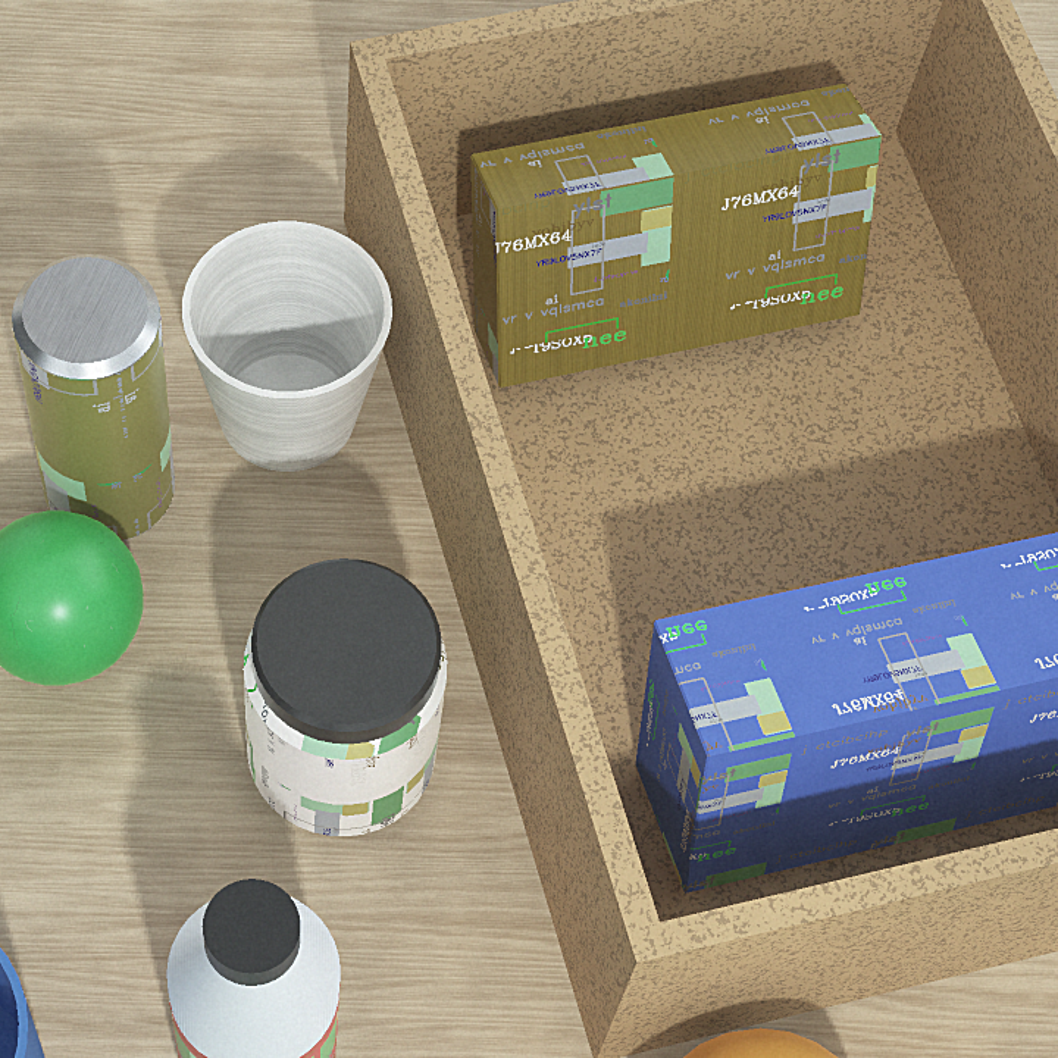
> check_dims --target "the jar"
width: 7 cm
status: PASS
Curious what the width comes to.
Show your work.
Real size = 7.0 cm (given)
There's nothing to calculate: the width is 7.0 cm.
